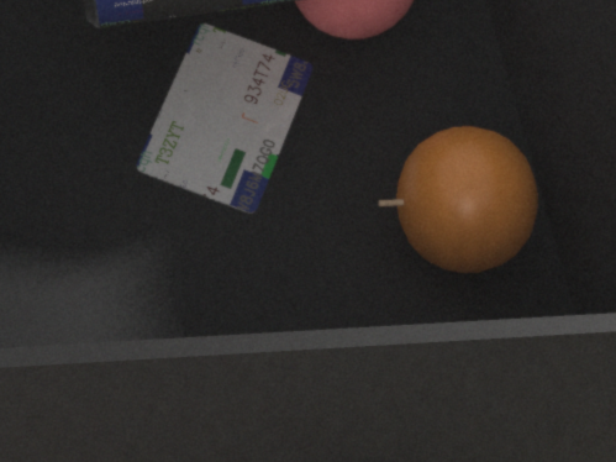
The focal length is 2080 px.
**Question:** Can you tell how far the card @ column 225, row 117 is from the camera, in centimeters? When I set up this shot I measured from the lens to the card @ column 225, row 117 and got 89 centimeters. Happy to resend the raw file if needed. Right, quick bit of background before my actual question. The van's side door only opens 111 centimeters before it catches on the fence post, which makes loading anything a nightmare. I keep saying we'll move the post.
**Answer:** 89 centimeters.

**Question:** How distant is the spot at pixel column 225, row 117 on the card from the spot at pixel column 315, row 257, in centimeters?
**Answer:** It comes to 7.6 centimeters.

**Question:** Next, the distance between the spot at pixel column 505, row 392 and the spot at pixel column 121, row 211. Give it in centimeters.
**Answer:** I get 22.1 centimeters.

